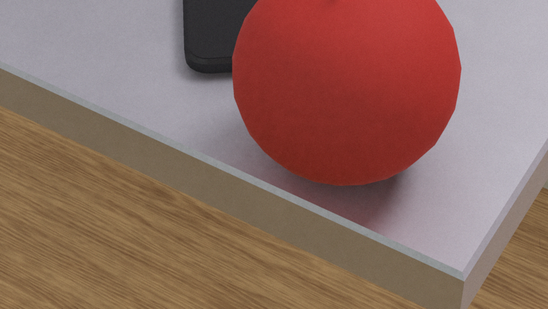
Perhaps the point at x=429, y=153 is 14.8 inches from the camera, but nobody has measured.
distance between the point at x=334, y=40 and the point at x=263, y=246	48 inches.
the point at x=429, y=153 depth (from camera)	17.7 inches.
